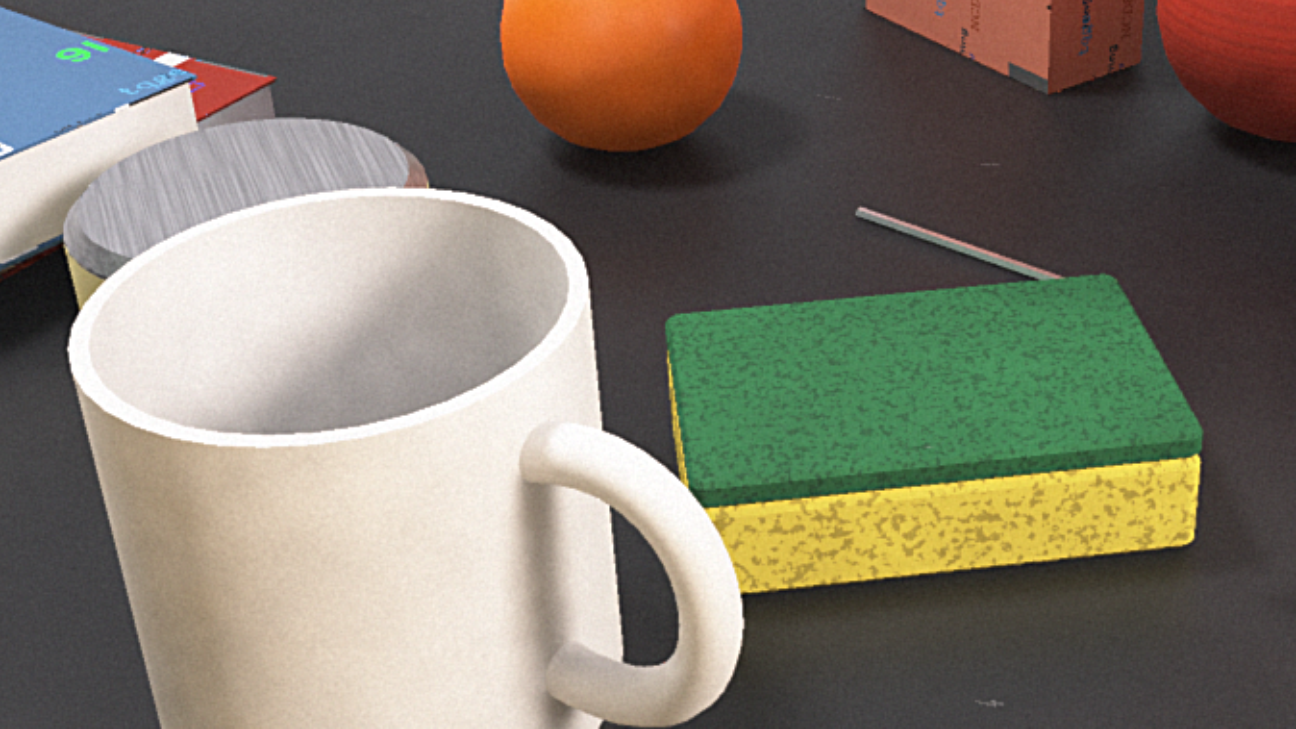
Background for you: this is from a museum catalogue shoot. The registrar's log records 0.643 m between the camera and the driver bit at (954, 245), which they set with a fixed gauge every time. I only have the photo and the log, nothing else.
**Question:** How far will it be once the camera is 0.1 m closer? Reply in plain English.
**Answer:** Going by the figure you gave, it's 0.543 m.

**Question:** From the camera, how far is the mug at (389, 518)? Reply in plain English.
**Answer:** The distance from the camera to the mug at (389, 518) is 0.383 m.

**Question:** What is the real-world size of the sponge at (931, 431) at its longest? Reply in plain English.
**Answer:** The overall length of the sponge at (931, 431) works out to 0.131 m.

